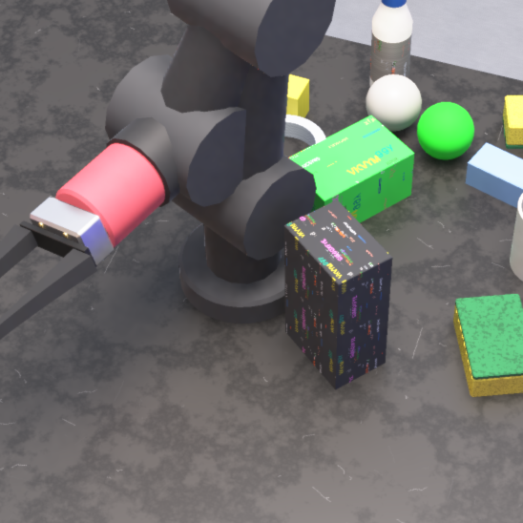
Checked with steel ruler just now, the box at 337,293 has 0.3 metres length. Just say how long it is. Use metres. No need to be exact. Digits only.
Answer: 0.3
